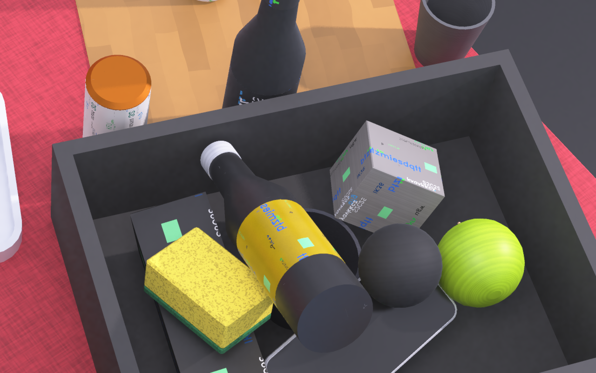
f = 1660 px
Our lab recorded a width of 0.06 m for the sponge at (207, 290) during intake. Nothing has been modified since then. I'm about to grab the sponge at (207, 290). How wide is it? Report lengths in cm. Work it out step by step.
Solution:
Actual size = 6.0 cm (from the question)
No estimate is needed, so the answer is 6.0 cm.
